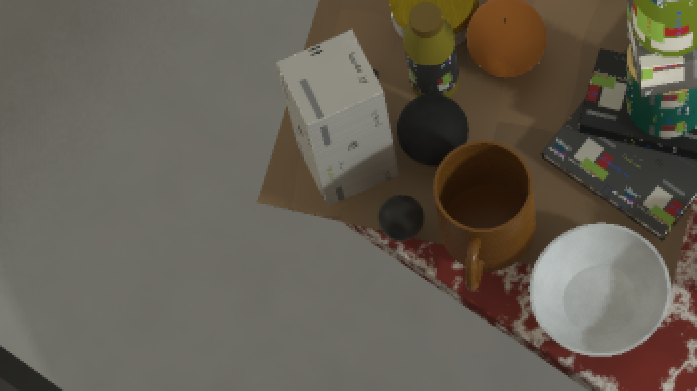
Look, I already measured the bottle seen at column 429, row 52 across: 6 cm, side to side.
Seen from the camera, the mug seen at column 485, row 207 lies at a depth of 373 cm.
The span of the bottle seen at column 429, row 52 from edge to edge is 6 cm.
